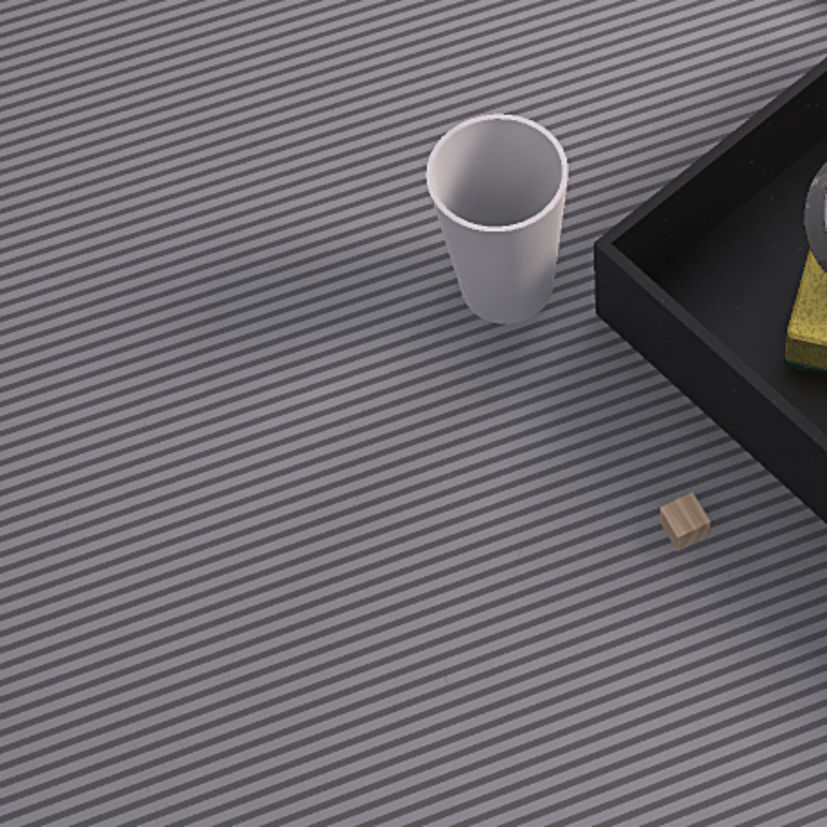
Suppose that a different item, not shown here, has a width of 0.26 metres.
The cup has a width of 0.06 metres.
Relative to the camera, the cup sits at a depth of 1.35 metres.
